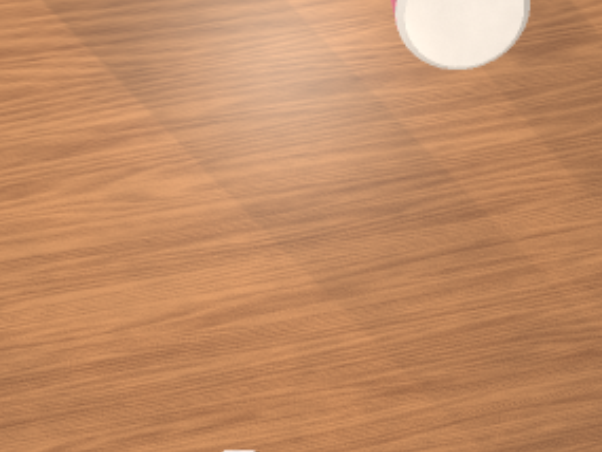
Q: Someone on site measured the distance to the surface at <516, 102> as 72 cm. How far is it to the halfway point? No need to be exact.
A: 36 cm
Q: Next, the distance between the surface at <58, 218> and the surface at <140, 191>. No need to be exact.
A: approximately 8 cm
